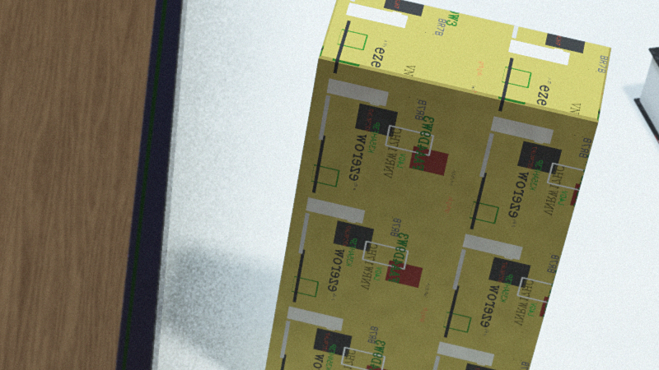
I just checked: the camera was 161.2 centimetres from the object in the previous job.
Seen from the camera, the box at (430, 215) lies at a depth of 87.6 centimetres.
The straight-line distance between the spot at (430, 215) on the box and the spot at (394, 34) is 6.8 centimetres.
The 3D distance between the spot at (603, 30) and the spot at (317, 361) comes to 27.4 centimetres.
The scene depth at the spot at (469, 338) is 91.4 centimetres.
